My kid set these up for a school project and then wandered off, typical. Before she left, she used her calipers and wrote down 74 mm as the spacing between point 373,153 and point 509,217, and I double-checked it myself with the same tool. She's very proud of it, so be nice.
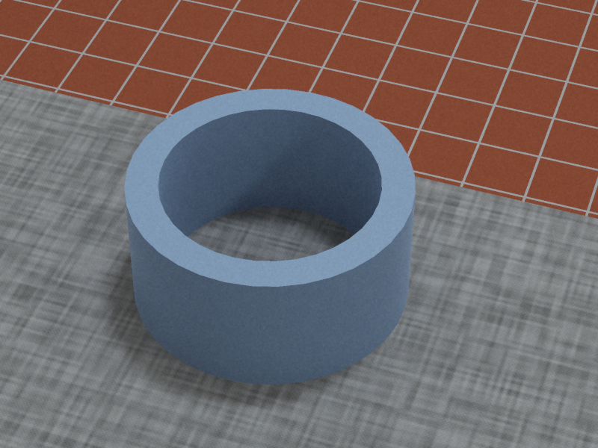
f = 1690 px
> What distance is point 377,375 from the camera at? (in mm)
578 mm.
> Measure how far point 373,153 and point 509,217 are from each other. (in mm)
74 mm.
